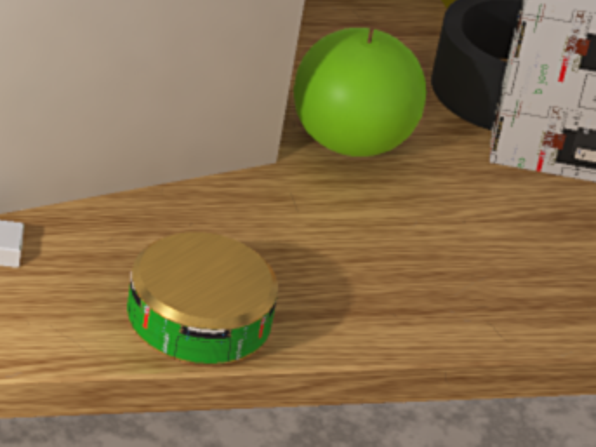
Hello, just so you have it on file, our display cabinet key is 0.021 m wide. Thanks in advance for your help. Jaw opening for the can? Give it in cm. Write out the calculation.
Distance from the camera: about 144.5 cm
Opposite edges: (131, 286), (273, 310)
Size in pixels = sqrt((273 - 131)^2 + (310 - 286)^2) = 144 px
Focal length: about 2530 px
True size = distance from the camera * size in pixels / focal length = 144.5 * 144 / 2530 = 8.2 cm
